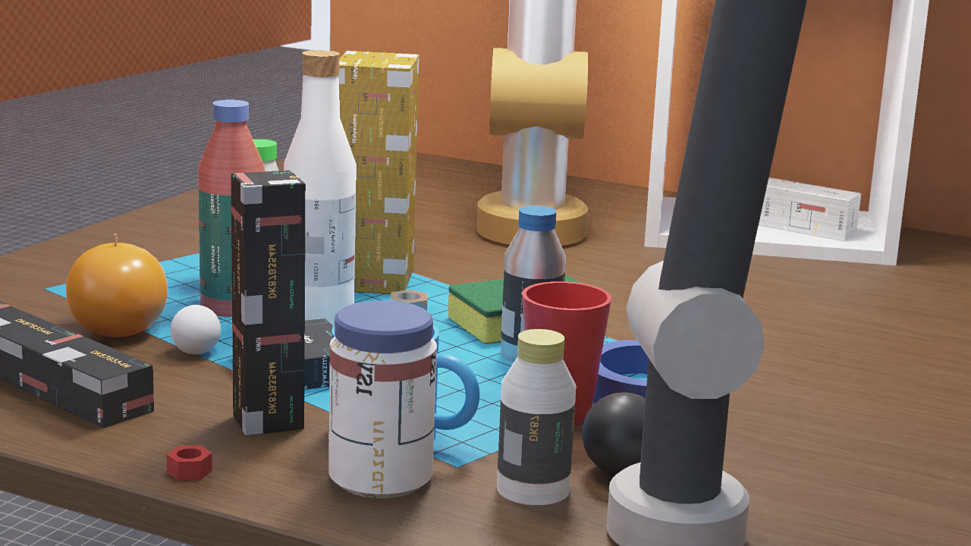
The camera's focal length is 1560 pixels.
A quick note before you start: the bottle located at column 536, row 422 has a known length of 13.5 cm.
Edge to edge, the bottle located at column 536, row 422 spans 5.6 cm.
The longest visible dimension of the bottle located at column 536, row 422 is 13.5 cm.
